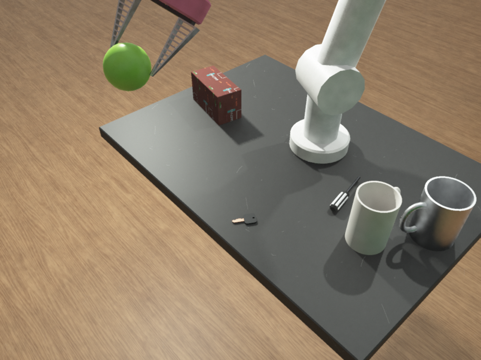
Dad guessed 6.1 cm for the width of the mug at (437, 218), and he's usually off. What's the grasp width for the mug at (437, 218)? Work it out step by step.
Distance ≈ 70.9 cm
Opposite edges: (418, 201), (462, 225)
Apparent size = √((462 - 418)² + (225 - 201)²) = 50 px
Focal length ≈ 430 px
True size = distance · apparent size / focal length = 70.9 · 50 / 430 = 8.2 cm
